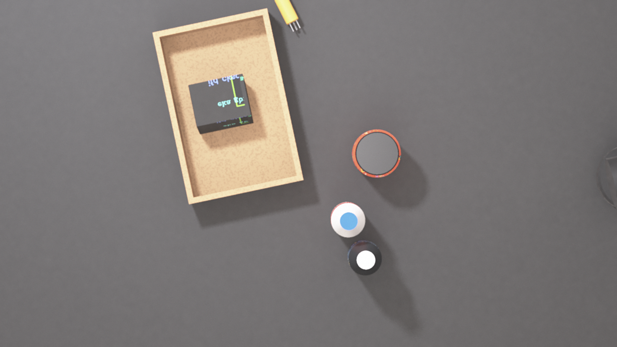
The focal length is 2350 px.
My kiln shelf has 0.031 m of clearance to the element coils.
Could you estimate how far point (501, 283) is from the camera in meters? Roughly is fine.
4.1 m.
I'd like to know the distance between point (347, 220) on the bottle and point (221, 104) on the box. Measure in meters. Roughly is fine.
They're about 0.3 m apart.
